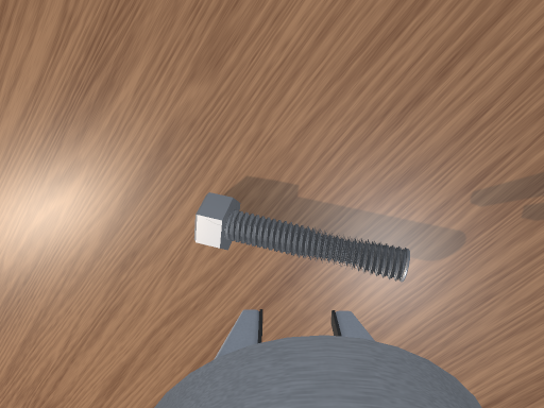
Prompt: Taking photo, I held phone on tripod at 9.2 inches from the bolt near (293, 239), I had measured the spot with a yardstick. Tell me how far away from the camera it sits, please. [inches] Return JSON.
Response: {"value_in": 9.2}

